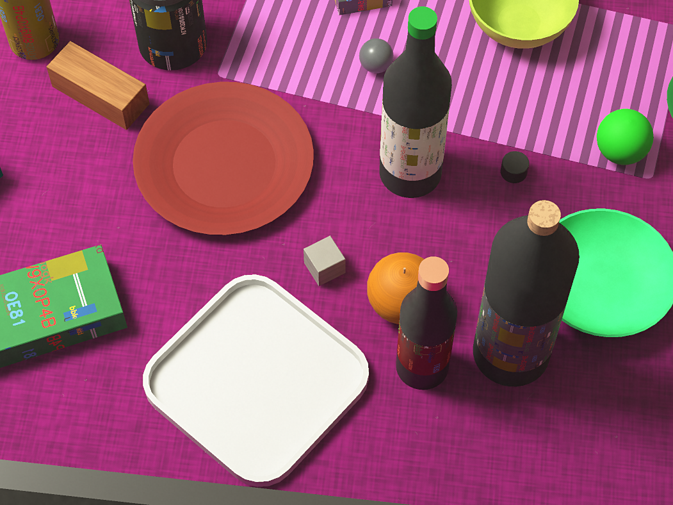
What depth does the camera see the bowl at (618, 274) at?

1.72 m

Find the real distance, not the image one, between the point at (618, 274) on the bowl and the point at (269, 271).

0.41 m

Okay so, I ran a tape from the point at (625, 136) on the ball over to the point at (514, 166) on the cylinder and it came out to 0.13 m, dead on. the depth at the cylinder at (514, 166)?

1.7 m

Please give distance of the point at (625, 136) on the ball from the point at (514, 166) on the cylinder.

0.13 m

